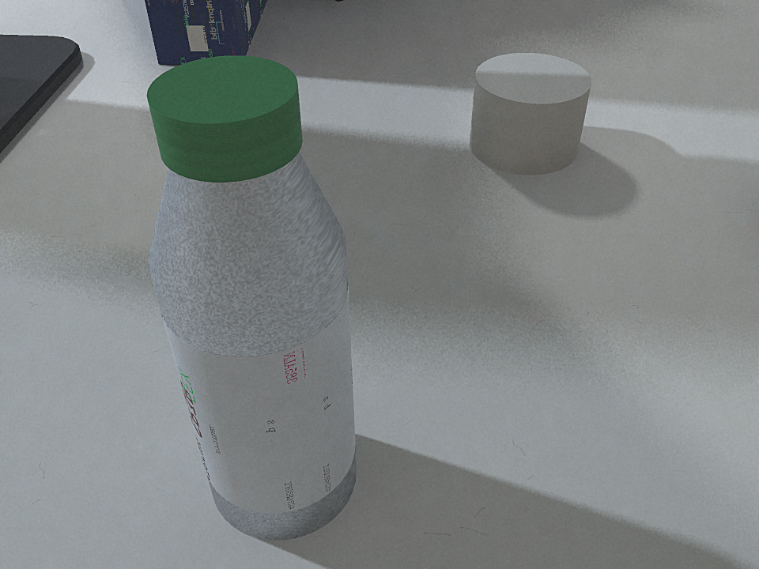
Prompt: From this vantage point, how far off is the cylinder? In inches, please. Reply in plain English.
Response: About 13.6 inches from the camera.

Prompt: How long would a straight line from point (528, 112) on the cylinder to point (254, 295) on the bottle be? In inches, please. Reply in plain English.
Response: The distance is about 9 inches.

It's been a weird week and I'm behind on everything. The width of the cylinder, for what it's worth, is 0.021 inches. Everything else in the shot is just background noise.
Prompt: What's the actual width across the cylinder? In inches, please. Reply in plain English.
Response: It looks closer to 2.1 inches, so I'd double-check that 0.021 inches.

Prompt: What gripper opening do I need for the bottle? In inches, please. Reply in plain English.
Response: Around 1.7 inches across.

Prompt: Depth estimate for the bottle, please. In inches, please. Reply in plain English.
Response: Estimated at 6.1 inches.

